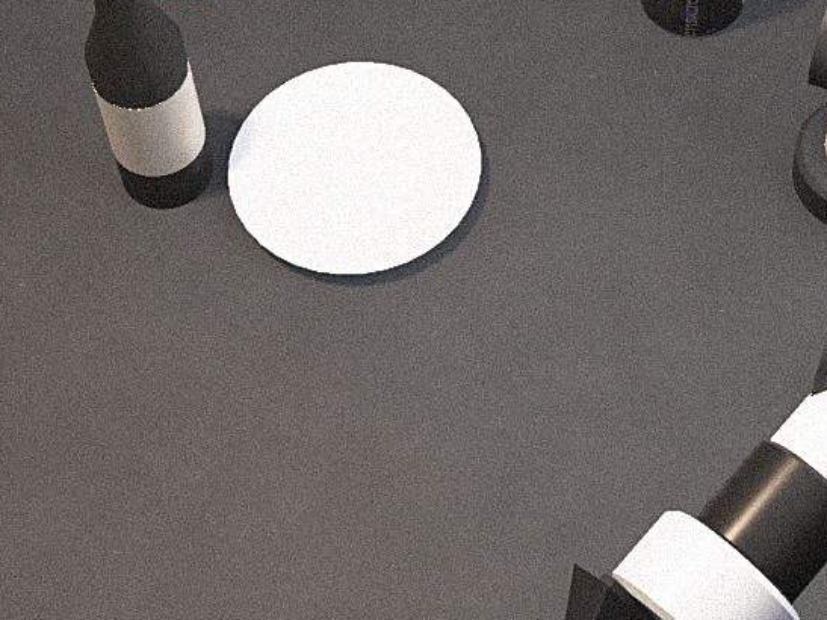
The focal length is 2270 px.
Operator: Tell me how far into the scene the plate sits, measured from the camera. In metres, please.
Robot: 1.49m.
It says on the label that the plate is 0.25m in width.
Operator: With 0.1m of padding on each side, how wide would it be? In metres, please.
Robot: 0.45m.
